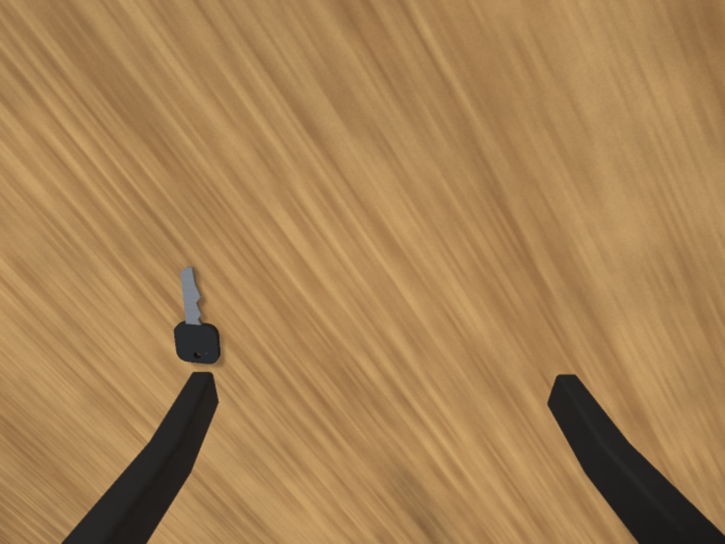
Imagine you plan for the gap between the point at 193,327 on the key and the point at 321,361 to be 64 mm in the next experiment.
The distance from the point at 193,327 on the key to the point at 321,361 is 65 mm.
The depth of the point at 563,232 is 169 mm.
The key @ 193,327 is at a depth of 198 mm.
